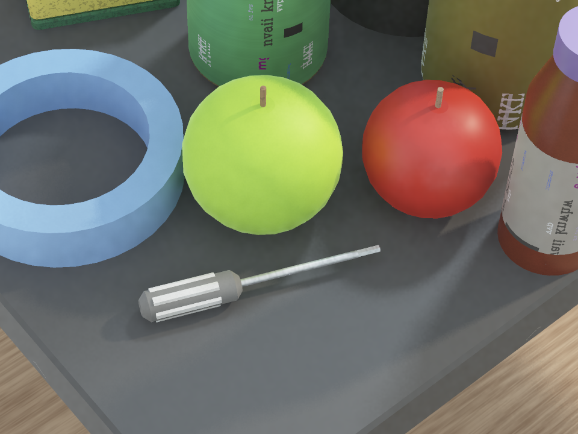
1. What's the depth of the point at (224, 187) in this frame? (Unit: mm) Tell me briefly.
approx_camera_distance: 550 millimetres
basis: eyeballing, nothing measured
About 613 millimetres from the camera.
